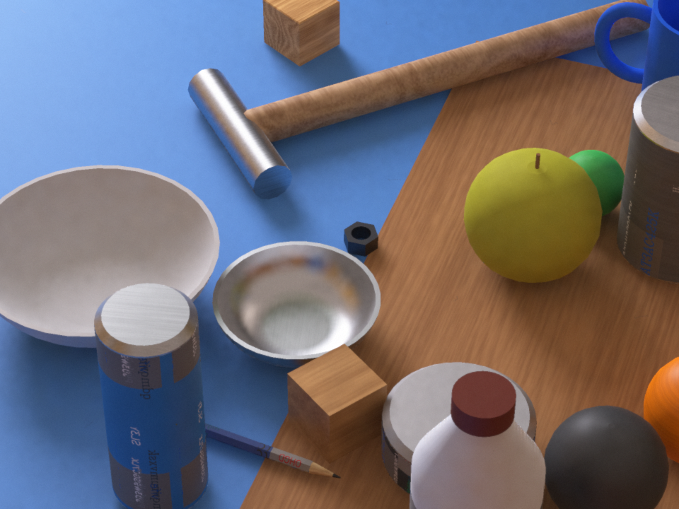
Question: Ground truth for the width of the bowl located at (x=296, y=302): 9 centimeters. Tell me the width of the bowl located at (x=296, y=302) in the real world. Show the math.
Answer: Physical size = 9.0 cm, as given
Answer: 9.0 cm
